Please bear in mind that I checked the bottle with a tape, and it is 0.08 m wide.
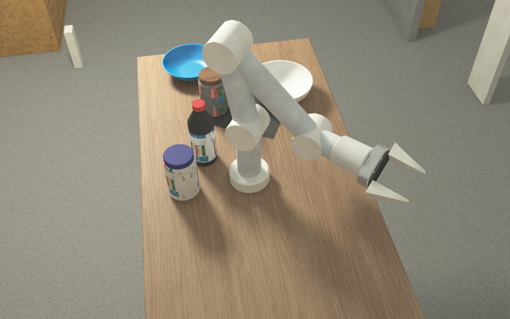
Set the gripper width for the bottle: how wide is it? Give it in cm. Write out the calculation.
Physical size = 8.0 cm (as stated)
Answer: 8.0 cm
